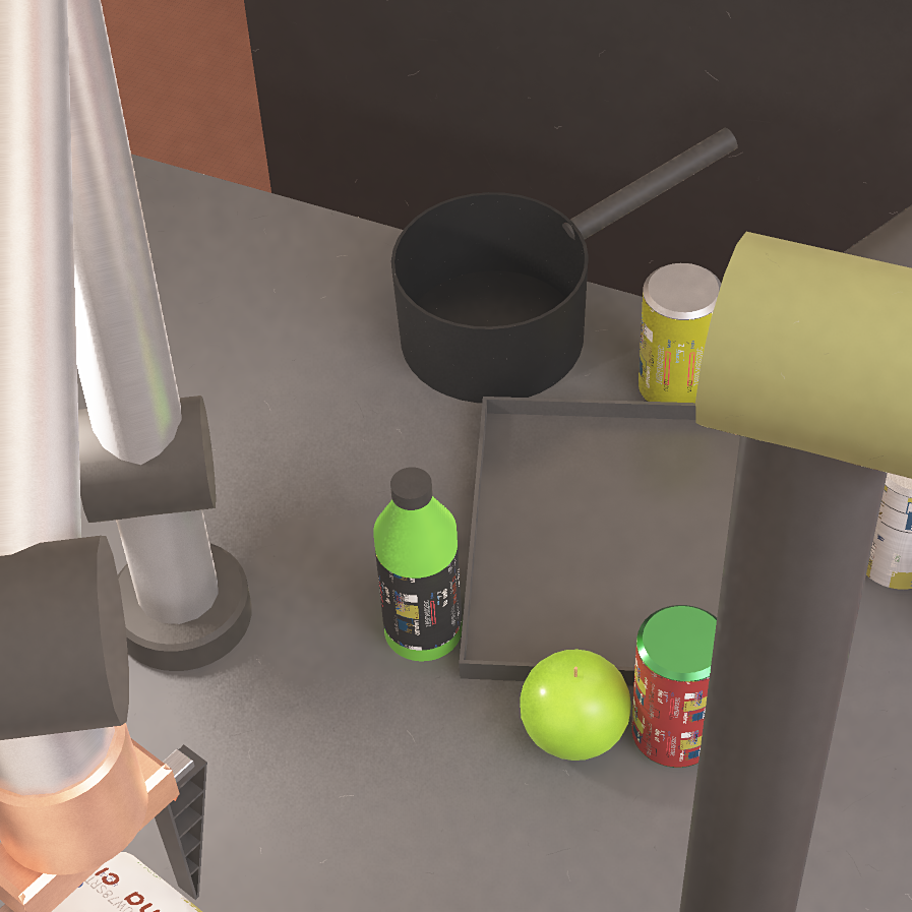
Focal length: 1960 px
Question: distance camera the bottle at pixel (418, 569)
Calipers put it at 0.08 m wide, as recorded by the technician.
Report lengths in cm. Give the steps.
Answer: Physical size: about 8.0 cm (as stated)
Edges: (377, 567), (458, 560)
Apparent size = sqrt((458 - 377)^2 + (567 - 560)^2) = 81 px
Depth = focal length * physical size / apparent size = 1960 * 8.0 / 81 = 193.6 cm
